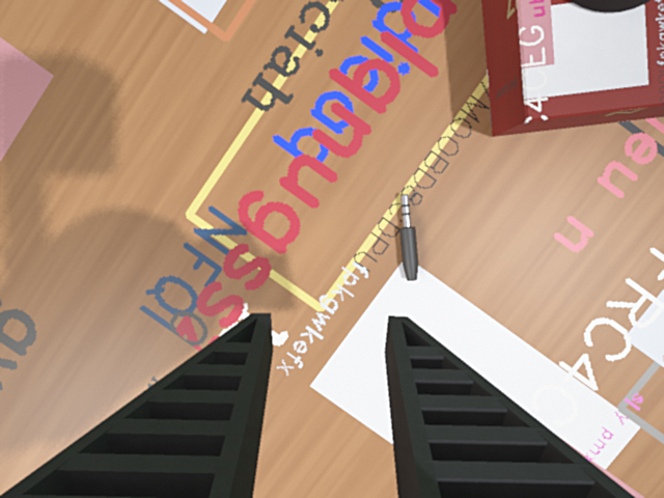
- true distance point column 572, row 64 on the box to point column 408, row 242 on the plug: 8.5 centimeters
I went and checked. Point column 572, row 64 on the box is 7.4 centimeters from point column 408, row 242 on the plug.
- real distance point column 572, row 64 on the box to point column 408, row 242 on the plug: 7.4 centimeters
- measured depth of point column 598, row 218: 17.2 centimeters
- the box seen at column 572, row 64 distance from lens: 13.6 centimeters
